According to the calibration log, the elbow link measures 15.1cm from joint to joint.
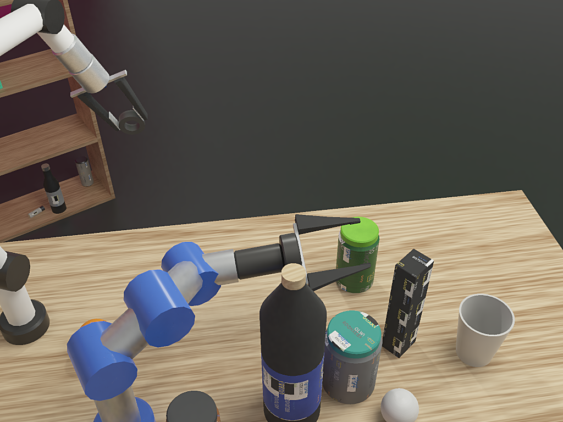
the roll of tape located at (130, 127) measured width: 5.4cm
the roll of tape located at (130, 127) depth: 133.3cm
